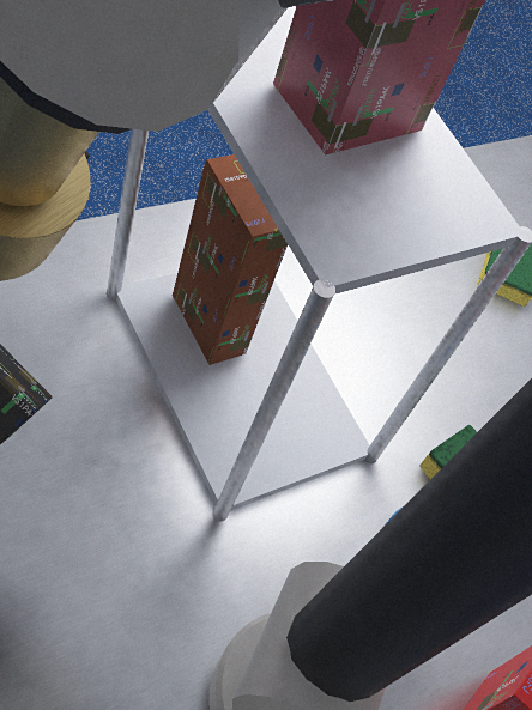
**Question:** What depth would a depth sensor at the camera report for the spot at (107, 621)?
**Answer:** 730 mm.

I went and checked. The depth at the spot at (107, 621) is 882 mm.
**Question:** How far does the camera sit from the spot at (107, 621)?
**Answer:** 882 mm.

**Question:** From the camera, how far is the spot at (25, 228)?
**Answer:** 460 mm.

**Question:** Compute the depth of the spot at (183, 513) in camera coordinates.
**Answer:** 960 mm.

